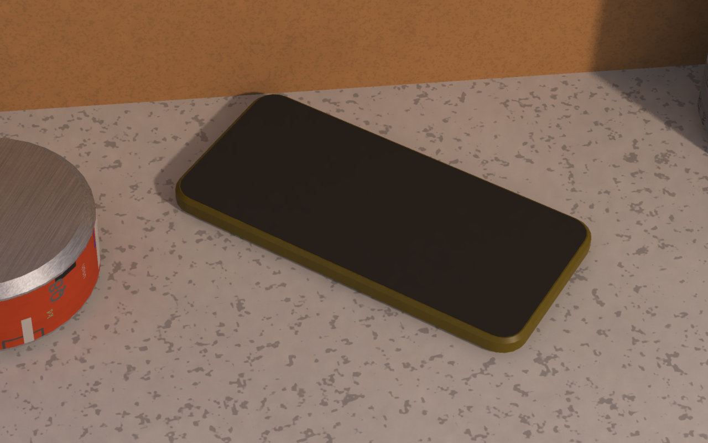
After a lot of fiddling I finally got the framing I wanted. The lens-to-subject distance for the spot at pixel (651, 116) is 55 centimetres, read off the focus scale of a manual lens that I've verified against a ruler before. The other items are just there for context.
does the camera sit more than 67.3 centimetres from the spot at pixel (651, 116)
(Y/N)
N.
